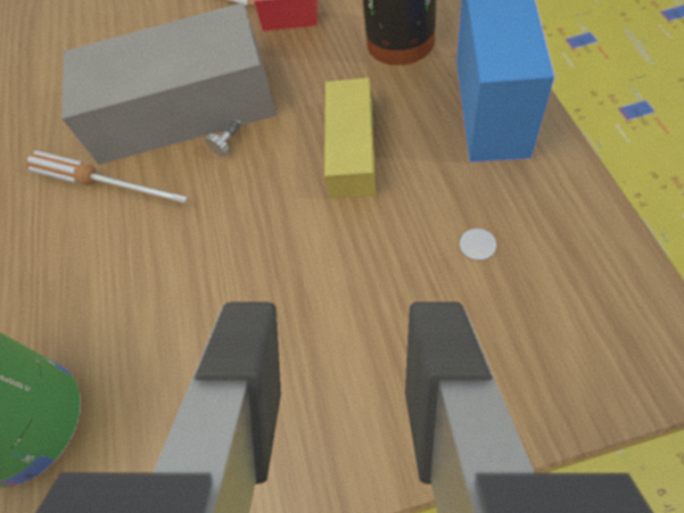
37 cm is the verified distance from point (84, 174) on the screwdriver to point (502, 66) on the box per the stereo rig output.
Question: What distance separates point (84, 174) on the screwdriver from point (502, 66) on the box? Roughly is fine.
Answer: 37 cm

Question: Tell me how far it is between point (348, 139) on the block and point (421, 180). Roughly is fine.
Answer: Approximately 7 cm

